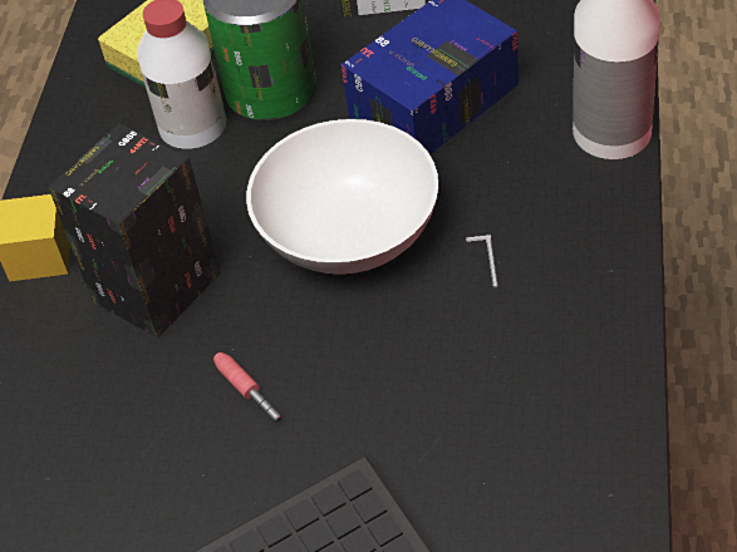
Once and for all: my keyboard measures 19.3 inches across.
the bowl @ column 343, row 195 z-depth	43.5 inches
